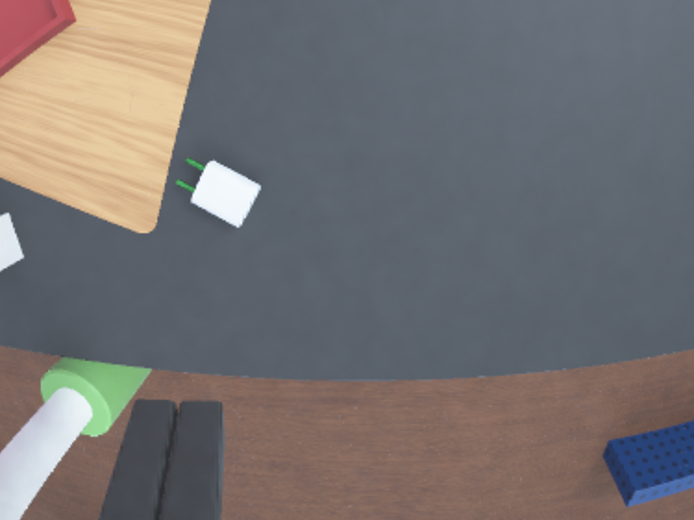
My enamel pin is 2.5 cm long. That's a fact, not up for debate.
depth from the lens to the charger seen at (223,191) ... 31 cm.
